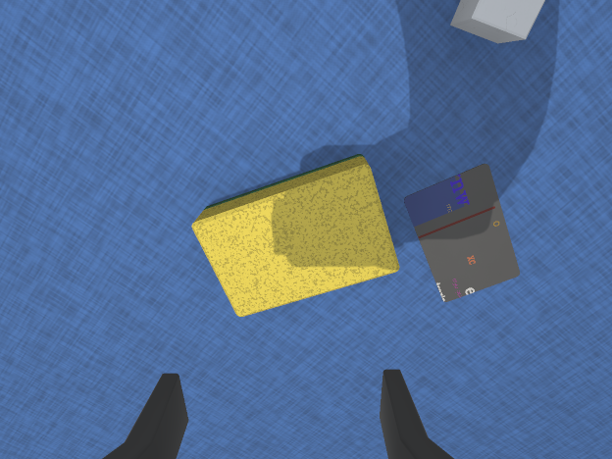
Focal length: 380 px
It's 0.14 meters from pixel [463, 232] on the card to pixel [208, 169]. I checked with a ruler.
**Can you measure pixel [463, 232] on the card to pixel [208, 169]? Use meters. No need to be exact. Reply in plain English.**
It's 0.14 meters.

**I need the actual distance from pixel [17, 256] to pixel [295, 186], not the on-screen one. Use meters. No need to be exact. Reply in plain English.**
0.17 meters

